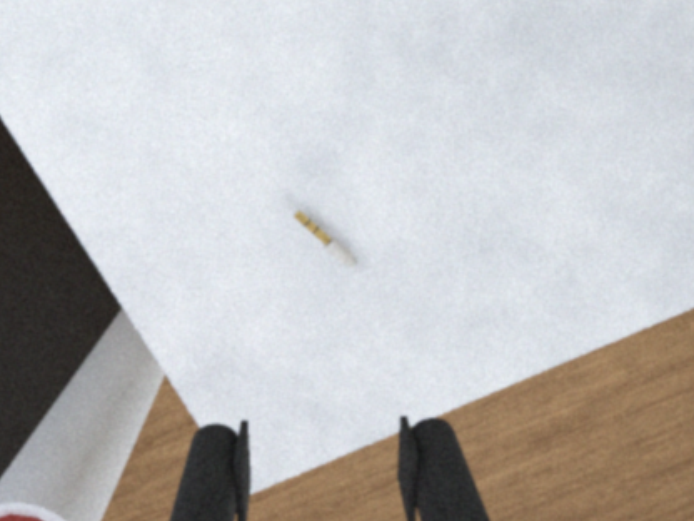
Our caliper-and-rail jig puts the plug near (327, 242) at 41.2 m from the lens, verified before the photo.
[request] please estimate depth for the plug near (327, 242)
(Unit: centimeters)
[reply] It looks closer to 41.2 centimetres, so I'd double-check that 41.2 m.
